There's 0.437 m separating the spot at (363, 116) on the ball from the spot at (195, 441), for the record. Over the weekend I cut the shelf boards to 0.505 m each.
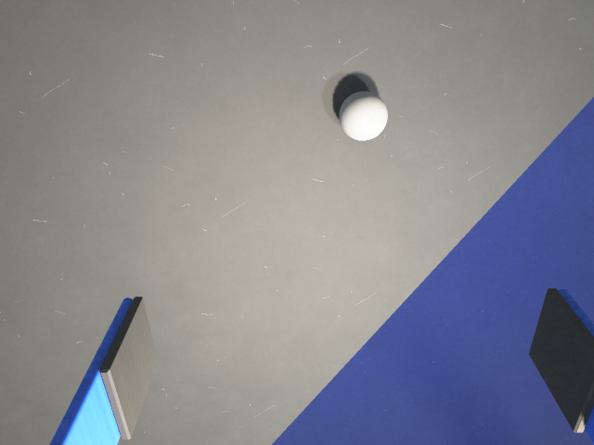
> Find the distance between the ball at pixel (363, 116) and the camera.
0.42 m
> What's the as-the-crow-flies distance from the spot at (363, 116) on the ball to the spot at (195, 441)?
0.437 m
